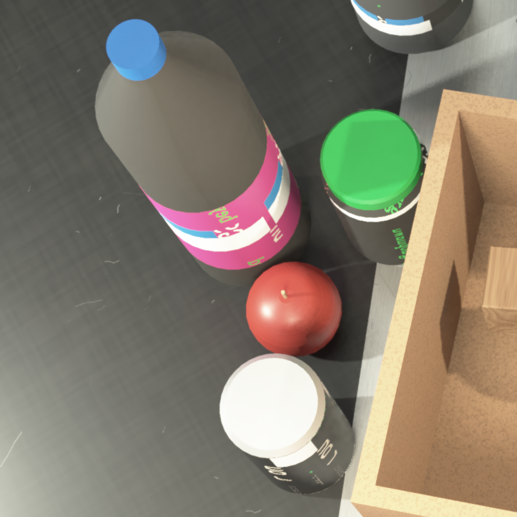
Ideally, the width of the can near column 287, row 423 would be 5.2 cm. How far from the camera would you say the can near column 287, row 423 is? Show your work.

Actual size ~ 6.4 cm
Opposite edges: (250, 460), (326, 387)
Size in pixels = sqrt((326 - 250)**2 + (460 - 387)**2) = 105 px
Focal length ~ 1960 px
Depth = focal length * actual size / size in pixels = 1960 * 6.4 / 105 = 119.5 cm
